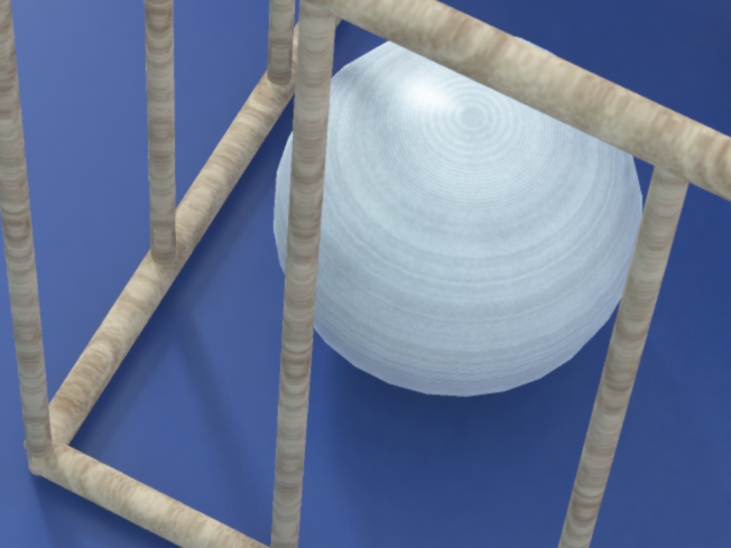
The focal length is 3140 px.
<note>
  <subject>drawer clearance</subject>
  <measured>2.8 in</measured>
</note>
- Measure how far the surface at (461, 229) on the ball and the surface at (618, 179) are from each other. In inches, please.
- Around 1.3 in
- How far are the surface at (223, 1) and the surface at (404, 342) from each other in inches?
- Around 4.4 in
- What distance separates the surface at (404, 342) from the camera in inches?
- Around 21.5 in
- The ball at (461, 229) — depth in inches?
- Around 21.1 in
